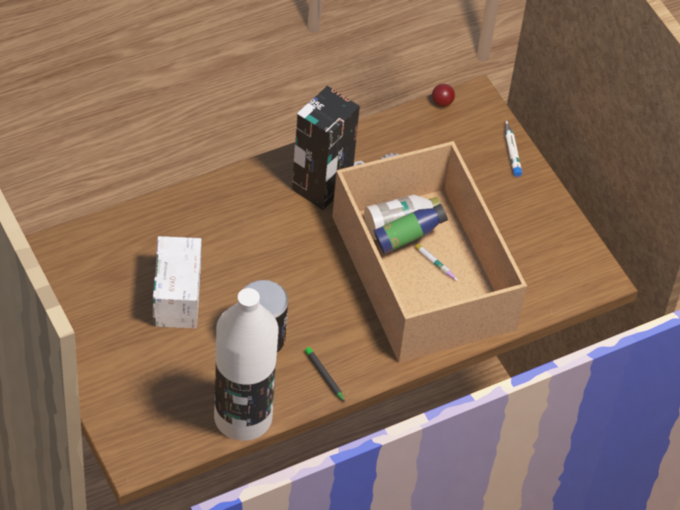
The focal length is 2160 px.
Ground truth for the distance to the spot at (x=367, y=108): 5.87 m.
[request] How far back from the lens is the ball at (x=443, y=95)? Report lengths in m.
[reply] about 4.58 m
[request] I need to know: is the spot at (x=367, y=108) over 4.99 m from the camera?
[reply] yes
